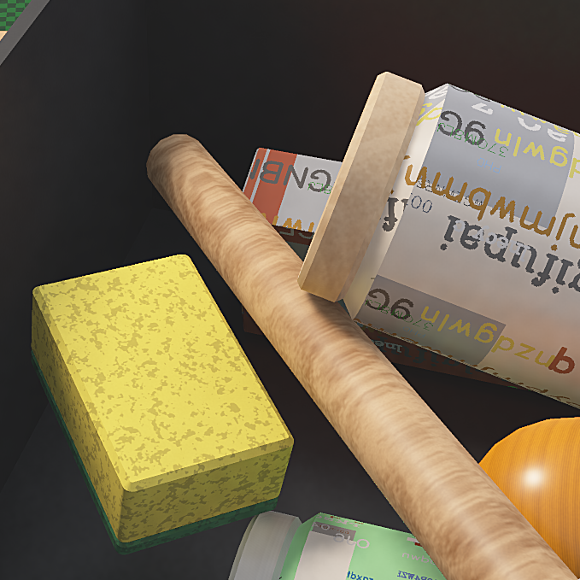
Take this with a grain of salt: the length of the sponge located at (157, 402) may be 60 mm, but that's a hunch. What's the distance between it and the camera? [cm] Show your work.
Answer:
Real span ≈ 9.2 cm
Opposite edges: (105, 271), (218, 525)
Span in the image = √((218 - 105)² + (525 - 271)²) = 278 px
Focal length ≈ 1320 px
Distance = focal length · real span / span in the image = 1320 · 9.2 / 278 = 43.7 cm
